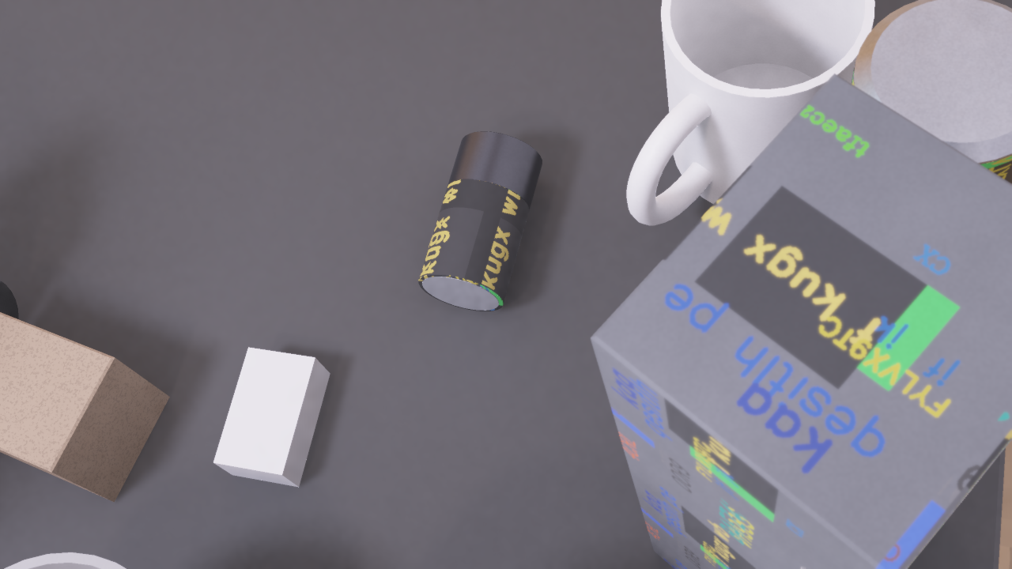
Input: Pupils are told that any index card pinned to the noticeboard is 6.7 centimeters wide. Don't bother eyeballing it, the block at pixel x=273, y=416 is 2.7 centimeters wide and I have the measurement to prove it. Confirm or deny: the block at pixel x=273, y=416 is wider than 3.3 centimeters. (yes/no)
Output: No.
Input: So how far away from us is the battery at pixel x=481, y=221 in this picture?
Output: The camera is 36.9 centimeters from the battery at pixel x=481, y=221.
